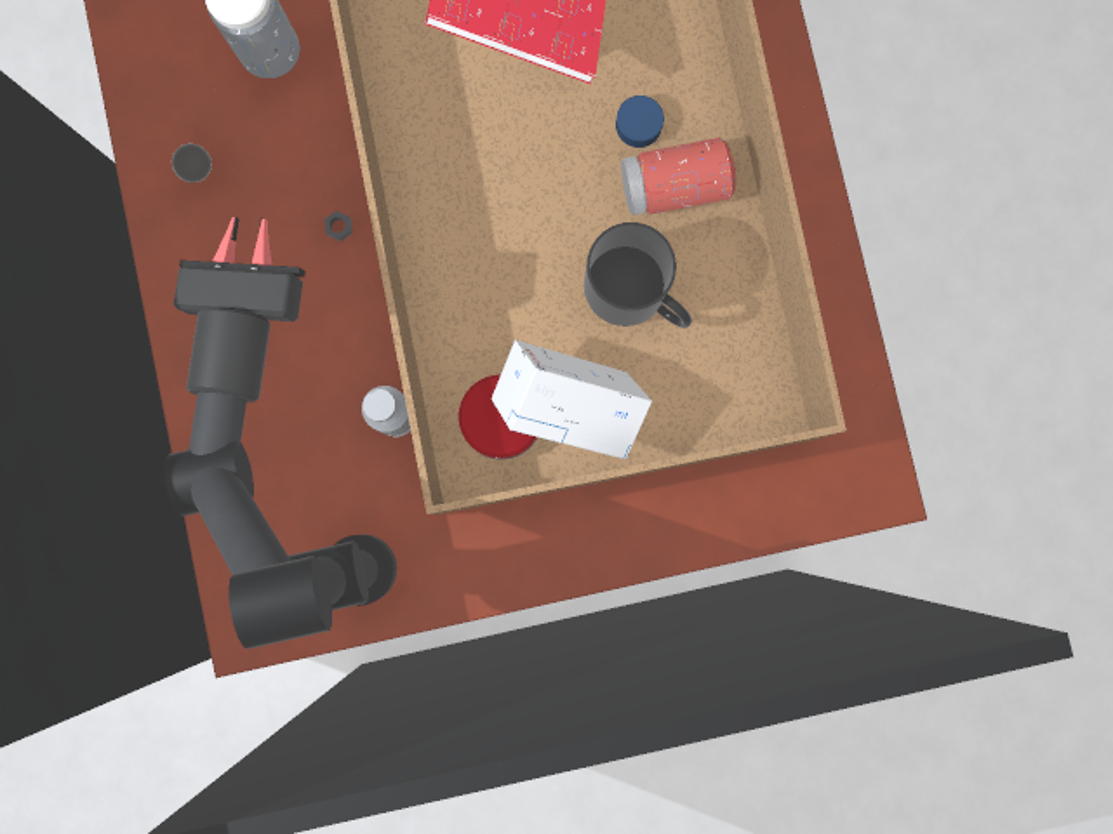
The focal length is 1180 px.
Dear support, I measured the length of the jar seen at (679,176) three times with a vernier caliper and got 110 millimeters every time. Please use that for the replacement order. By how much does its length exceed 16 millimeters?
94 millimeters
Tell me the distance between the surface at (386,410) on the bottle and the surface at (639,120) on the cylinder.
408 millimeters
